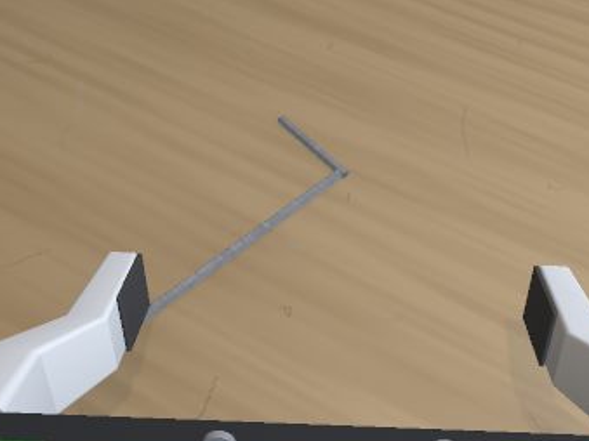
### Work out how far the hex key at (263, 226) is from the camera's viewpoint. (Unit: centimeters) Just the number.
17.2

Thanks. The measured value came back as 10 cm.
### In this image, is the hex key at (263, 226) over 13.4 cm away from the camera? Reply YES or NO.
NO

